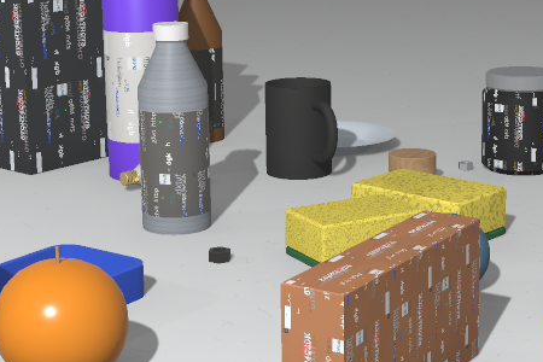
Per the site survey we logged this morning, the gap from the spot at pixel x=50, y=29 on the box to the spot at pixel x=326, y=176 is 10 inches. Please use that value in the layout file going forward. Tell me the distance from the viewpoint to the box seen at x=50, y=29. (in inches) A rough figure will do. ~40 inches
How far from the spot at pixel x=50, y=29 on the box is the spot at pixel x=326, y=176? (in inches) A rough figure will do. 10 inches
